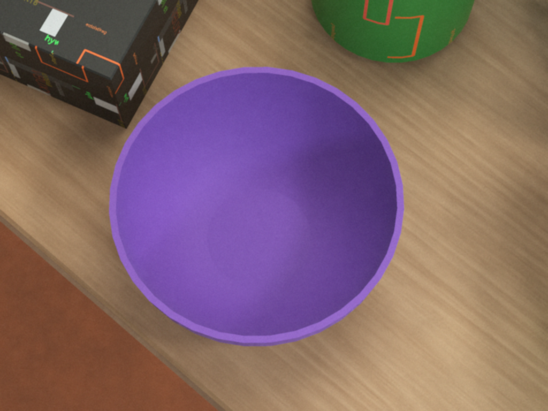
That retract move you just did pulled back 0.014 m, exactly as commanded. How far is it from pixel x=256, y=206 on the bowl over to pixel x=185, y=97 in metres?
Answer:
0.07
